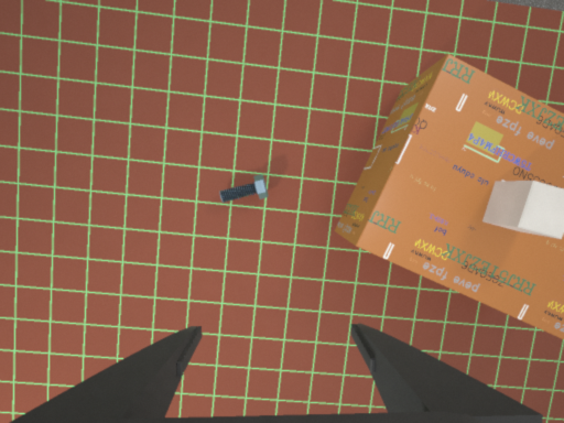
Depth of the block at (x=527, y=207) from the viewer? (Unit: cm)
22 cm.

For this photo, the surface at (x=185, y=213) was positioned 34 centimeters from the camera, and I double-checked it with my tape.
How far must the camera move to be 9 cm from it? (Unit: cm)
25 cm.

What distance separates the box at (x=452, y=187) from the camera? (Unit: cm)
25.8 cm.

